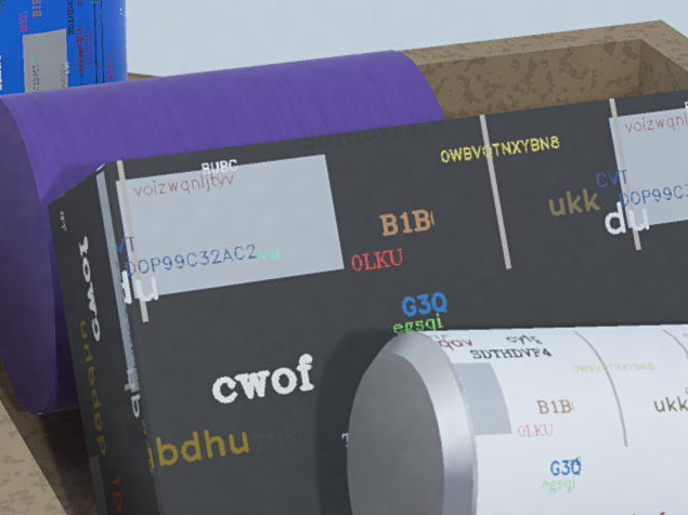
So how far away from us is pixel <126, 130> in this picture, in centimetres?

roughly 69.1 cm

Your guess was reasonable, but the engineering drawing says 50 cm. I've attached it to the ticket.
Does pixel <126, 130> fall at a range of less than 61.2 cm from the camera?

yes

